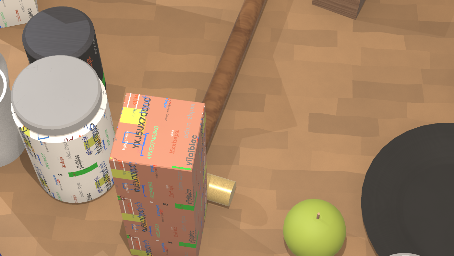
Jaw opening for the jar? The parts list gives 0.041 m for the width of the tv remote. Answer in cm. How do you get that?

Distance from the camera ≈ 74.6 cm
Opposite edges: (25, 146), (110, 111)
Size in the image = sqrt((110 - 25)^2 + (146 - 111)^2) = 92 px
Focal length ≈ 790 px
Real size = distance from the camera * size in the image / focal length = 74.6 * 92 / 790 = 8.7 cm
